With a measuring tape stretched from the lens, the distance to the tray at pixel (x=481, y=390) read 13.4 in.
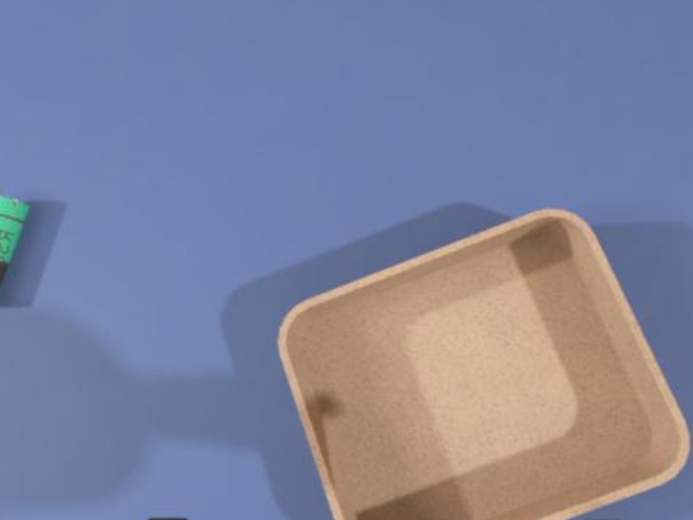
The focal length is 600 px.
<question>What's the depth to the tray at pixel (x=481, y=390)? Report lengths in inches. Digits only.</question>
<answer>13.4</answer>
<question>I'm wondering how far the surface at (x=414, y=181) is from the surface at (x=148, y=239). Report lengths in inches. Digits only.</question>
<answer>6.9</answer>
